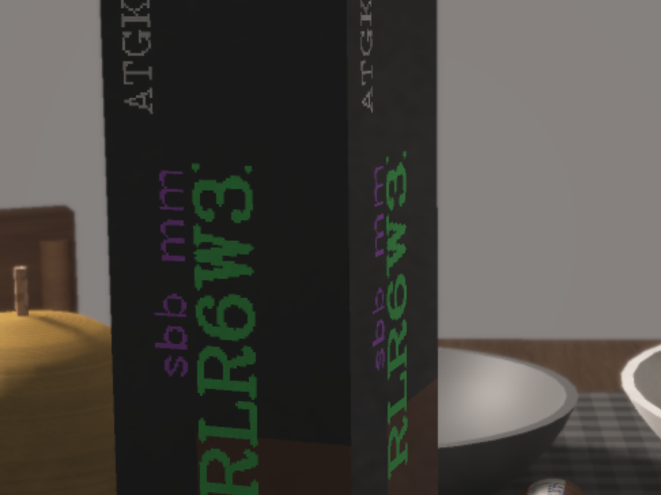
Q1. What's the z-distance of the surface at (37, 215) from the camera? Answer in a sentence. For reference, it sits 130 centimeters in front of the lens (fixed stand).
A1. The distance from the camera to the surface at (37, 215) is 130 centimeters.

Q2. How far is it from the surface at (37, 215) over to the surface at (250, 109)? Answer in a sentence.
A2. A straight line from the surface at (37, 215) to the surface at (250, 109) would be 112.9 centimeters long.

